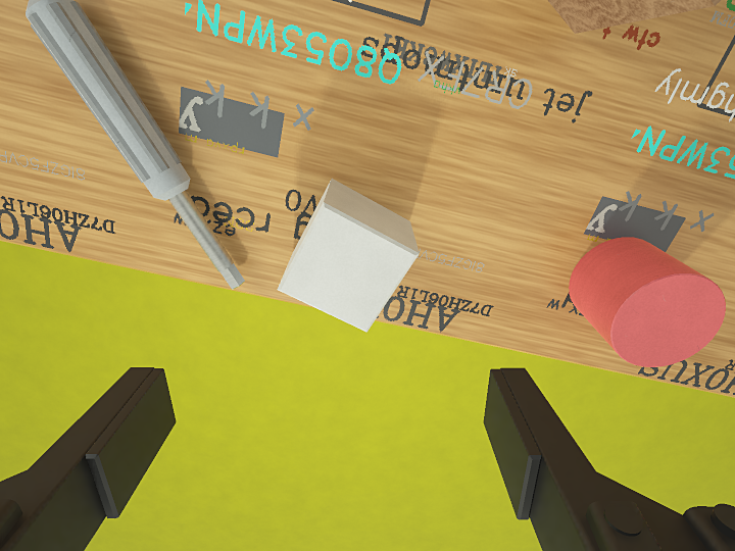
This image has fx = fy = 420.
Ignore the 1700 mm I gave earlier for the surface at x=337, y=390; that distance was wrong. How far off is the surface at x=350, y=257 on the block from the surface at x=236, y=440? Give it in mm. ~1389 mm
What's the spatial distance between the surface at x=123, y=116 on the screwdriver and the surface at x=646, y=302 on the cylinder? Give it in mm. ~209 mm
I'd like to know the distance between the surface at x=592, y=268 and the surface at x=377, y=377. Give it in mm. ~1109 mm
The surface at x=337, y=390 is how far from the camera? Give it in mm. ~1272 mm
